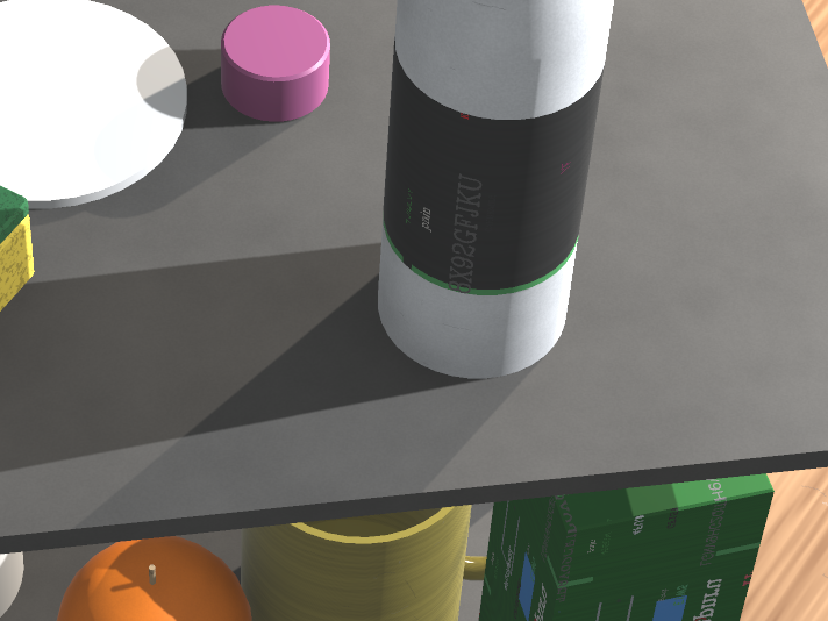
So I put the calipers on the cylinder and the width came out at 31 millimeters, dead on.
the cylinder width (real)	31 millimeters.
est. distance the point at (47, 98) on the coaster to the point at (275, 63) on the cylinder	68 millimeters.
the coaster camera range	746 millimeters.
